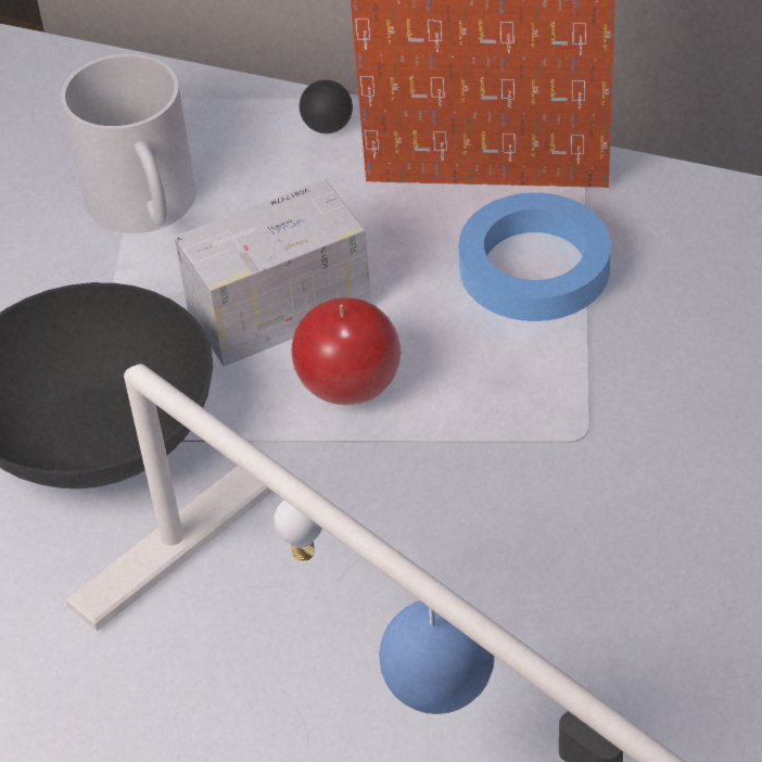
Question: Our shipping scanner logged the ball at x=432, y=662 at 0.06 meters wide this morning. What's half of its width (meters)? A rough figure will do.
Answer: 0.03

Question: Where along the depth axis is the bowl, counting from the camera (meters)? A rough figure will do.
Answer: 1.39

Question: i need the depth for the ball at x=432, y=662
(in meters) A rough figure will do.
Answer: 1.09

